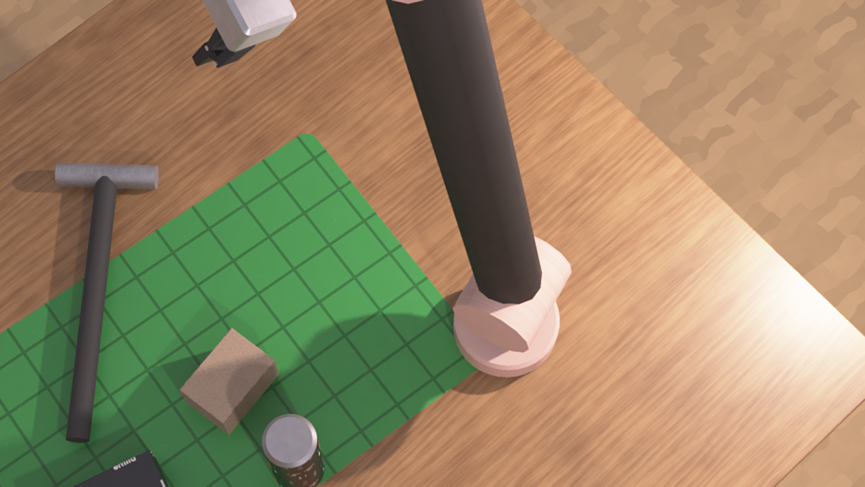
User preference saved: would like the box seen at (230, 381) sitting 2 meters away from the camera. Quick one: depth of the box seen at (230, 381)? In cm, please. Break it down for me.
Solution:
True span ≈ 8.8 cm
Edges: (202, 414), (257, 347)
Apparent span = √((257 − 202)² + (414 − 347)²) = 87 px
Focal length ≈ 1450 px
Depth = focal length × true span ÷ apparent span = 1450 × 8.8 ÷ 87 = 146.7 cm
